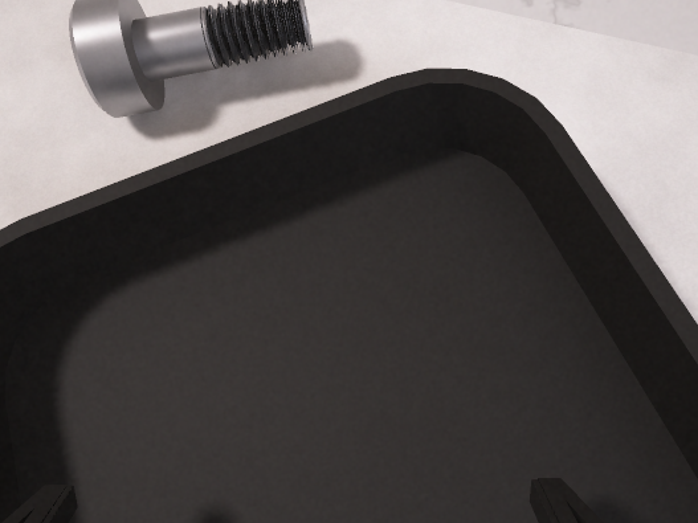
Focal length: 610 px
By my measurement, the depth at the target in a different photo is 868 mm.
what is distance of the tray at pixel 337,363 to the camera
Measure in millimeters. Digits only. 168
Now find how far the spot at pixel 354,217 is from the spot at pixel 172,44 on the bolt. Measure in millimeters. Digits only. 78
